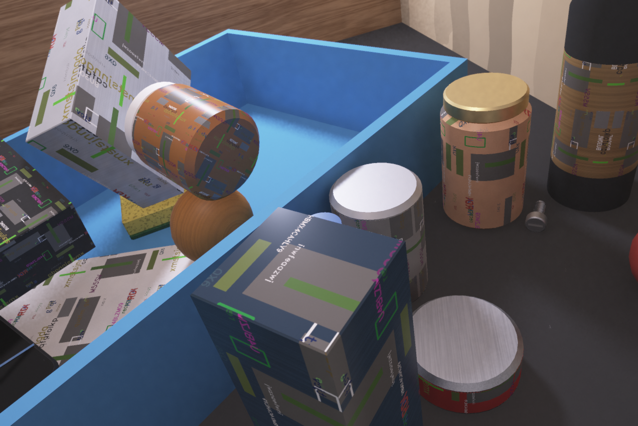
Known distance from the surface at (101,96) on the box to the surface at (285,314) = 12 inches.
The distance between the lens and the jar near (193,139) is 12.9 inches.
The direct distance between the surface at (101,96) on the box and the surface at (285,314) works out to 12 inches.
